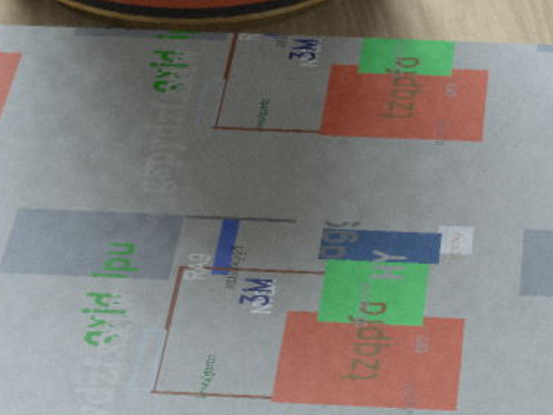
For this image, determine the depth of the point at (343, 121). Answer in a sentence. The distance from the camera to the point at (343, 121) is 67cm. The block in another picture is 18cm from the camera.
The z-distance from the camera to the point at (343, 121) is 67cm.
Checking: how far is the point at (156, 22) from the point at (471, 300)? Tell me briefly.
Straight-line distance, the point at (156, 22) to the point at (471, 300): 16.4cm.
